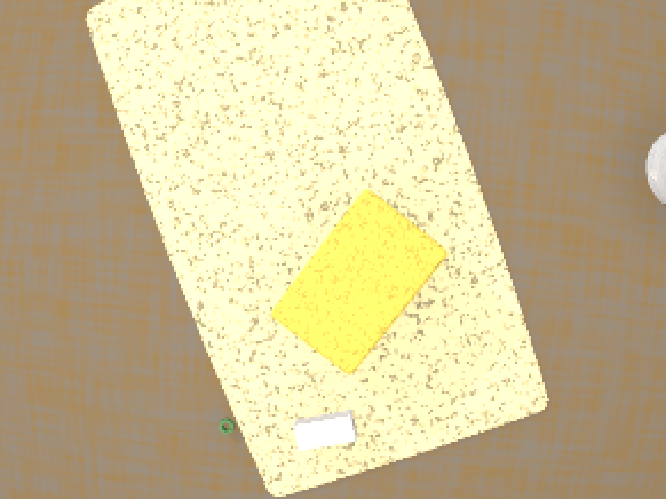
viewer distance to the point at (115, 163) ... 16.4 inches
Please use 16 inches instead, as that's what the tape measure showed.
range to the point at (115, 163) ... 16 inches
